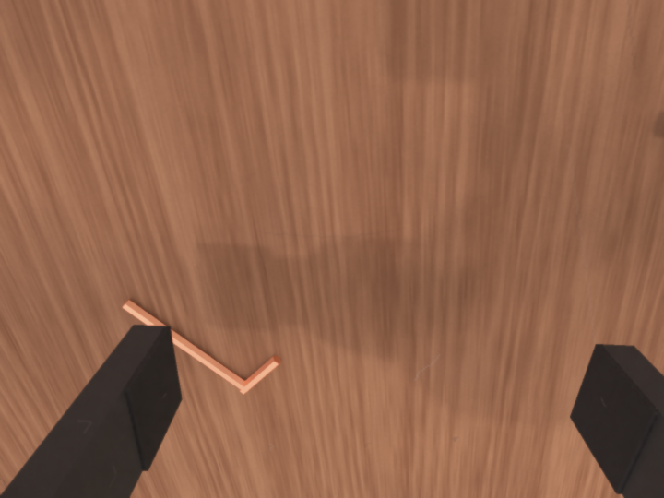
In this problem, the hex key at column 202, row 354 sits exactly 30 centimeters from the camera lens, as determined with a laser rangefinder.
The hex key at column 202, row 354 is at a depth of 30 centimeters.
